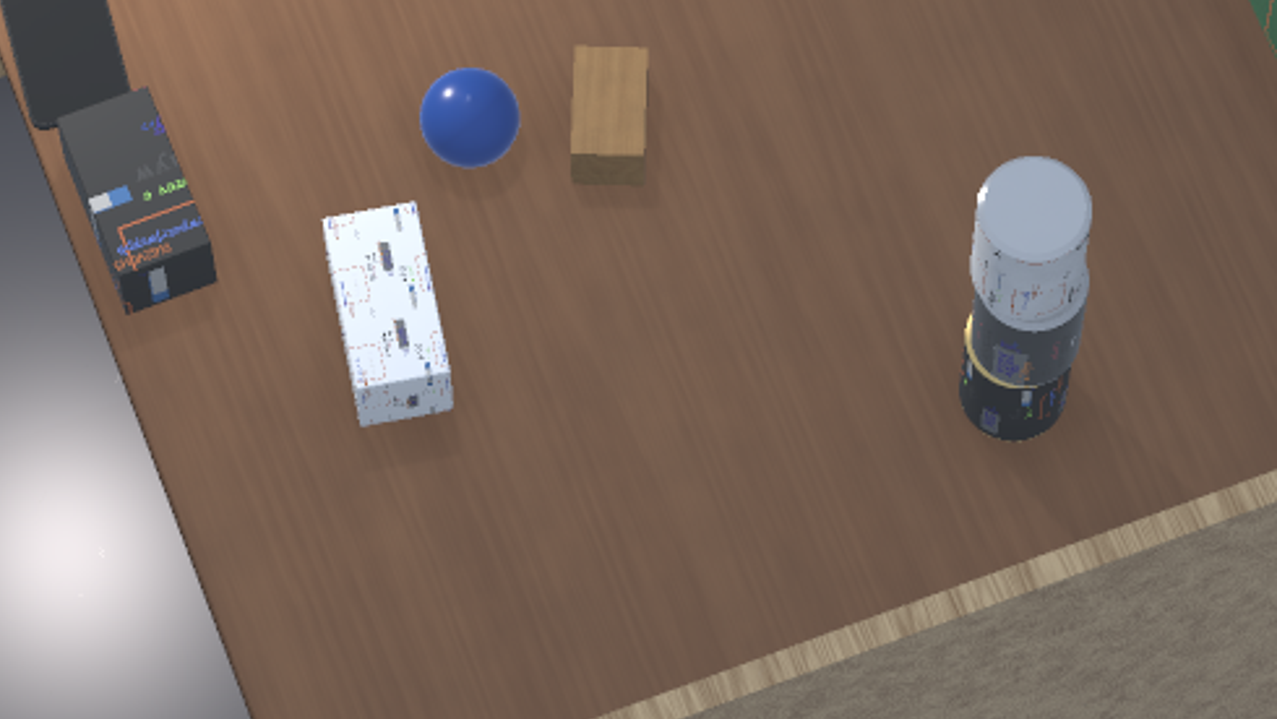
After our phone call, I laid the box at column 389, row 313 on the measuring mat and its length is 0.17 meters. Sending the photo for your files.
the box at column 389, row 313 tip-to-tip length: 0.17 meters
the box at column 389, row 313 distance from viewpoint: 5.34 meters
